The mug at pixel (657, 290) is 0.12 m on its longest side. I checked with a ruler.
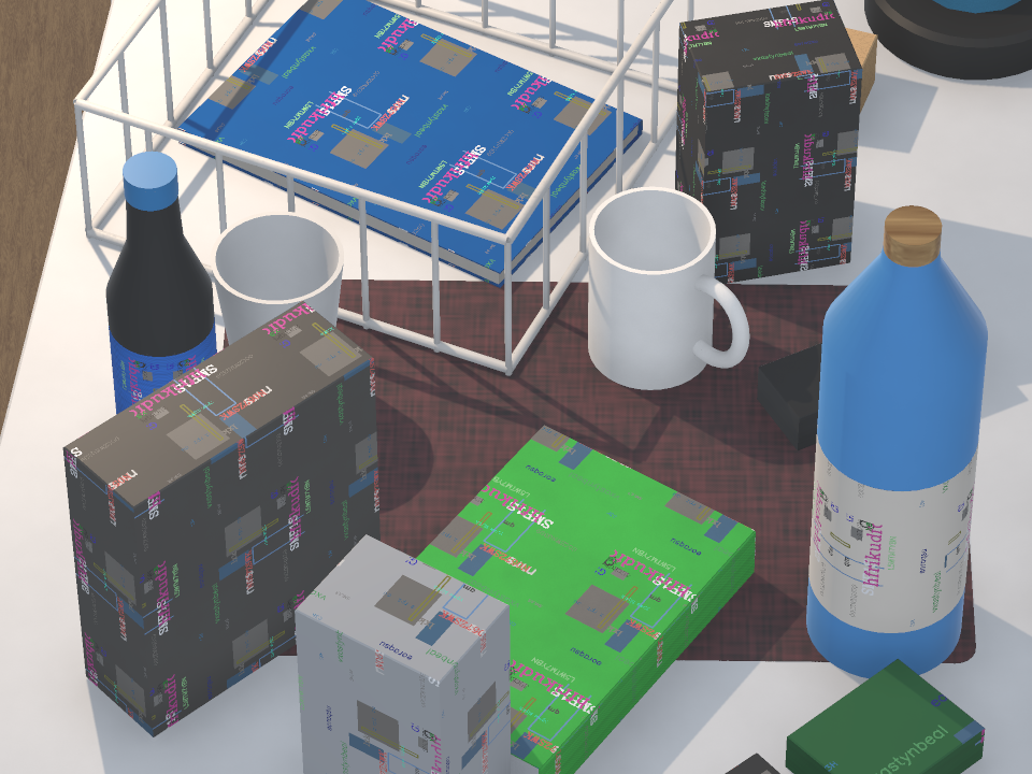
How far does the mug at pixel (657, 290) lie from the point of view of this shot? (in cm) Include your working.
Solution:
Physical size ≈ 12.0 cm (from the question)
Endpoints: (620, 192), (683, 383)
Size in the image = √((683 − 620)² + (383 − 192)²) = 201 px
Focal length ≈ 4930 px
Depth = focal length × physical size ÷ size in the image = 4930 × 12.0 ÷ 201 = 294.3 cm
